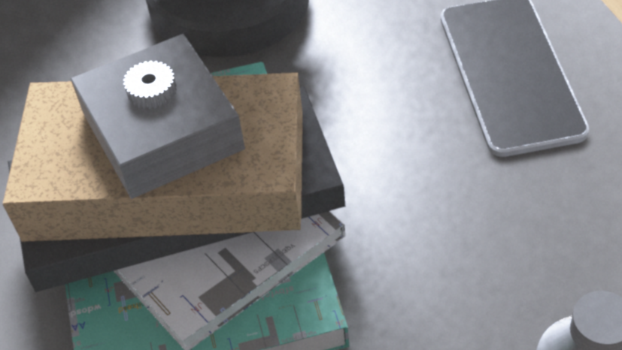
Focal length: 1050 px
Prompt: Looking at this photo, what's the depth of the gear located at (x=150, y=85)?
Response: ~618 mm

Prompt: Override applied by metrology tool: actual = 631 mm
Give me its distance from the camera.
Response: 631 mm

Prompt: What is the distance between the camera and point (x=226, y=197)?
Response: ~632 mm

